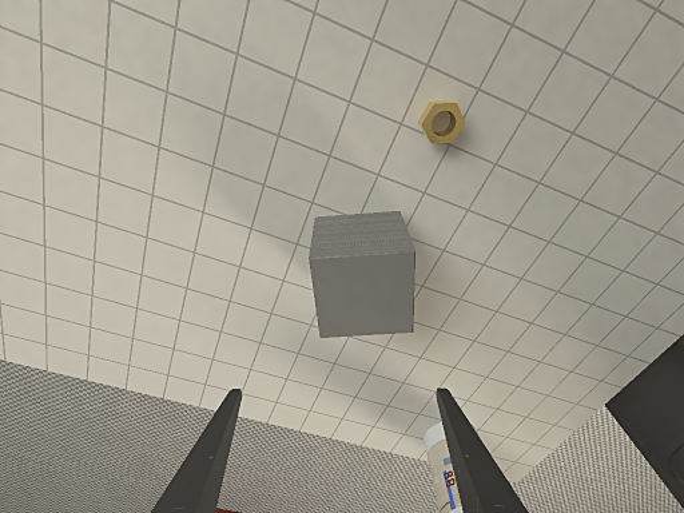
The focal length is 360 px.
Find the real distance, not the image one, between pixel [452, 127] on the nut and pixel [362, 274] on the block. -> ~89 millimeters.
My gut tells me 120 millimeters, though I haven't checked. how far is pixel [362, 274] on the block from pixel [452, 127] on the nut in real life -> ~89 millimeters.
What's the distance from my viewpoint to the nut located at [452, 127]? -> ~184 millimeters.
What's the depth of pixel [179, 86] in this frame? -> ~180 millimeters.
